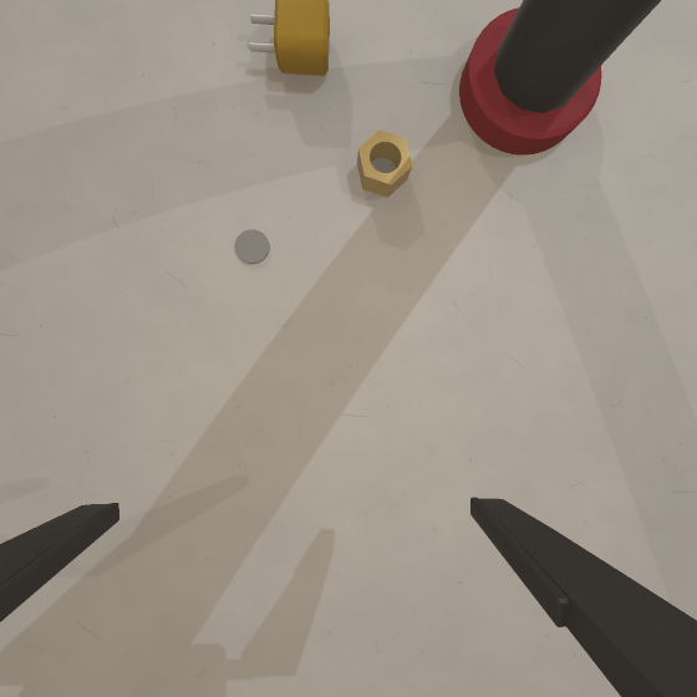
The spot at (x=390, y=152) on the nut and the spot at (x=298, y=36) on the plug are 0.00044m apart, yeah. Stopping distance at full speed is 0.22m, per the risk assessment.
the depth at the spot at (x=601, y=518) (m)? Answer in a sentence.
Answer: It's 0.225m away.
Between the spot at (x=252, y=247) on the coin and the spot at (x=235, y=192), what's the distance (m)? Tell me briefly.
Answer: 0.041m
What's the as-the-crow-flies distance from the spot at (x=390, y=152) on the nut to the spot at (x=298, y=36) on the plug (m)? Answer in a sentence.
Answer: That 0.00044m doesn't fit this picture. I'd estimate 0.088m.
